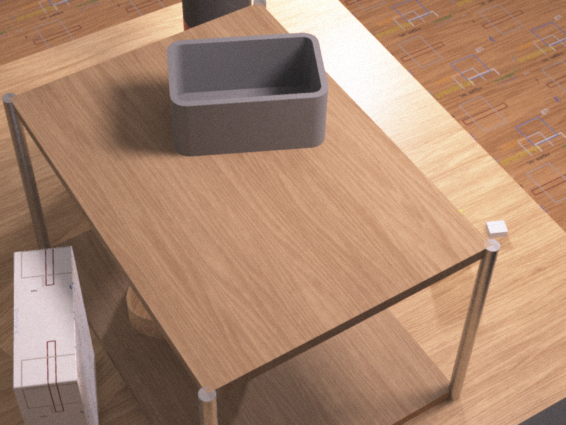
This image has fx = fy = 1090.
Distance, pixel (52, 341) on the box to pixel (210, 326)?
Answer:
0.16 m
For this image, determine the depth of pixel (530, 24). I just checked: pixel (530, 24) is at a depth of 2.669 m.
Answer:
2.669 m
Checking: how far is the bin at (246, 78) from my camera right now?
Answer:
1.13 m
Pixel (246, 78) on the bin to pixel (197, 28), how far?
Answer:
0.116 m
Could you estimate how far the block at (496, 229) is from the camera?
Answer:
1.36 m
